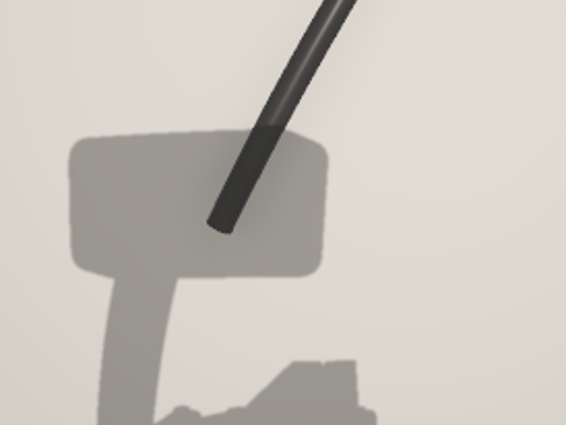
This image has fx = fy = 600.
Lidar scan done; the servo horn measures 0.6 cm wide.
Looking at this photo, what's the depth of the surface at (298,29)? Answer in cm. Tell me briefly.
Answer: The depth of the surface at (298,29) is 13.5 cm.
